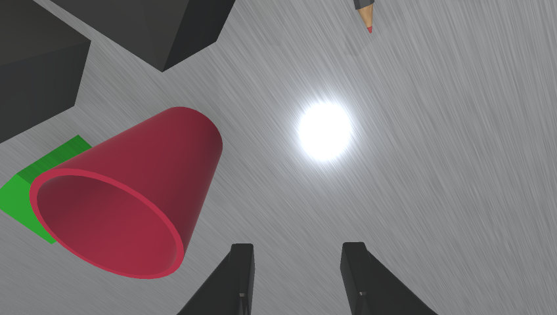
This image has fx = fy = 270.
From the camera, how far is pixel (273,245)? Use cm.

22cm

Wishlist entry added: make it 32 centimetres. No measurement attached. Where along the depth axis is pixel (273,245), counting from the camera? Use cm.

22cm

